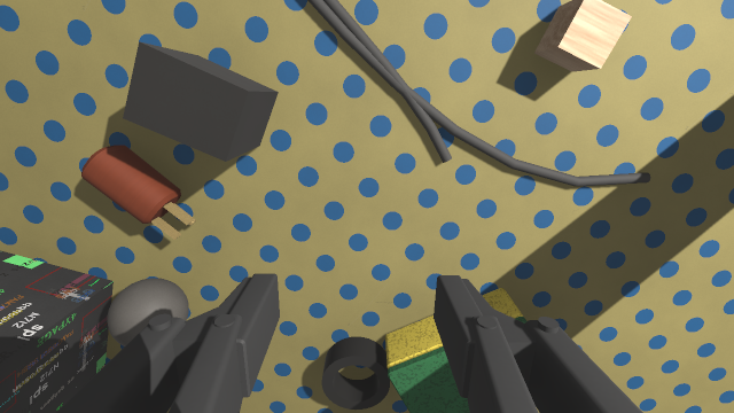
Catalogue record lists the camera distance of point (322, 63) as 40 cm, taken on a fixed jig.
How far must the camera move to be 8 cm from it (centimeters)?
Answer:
Going by the figure you gave, it's 32 cm.
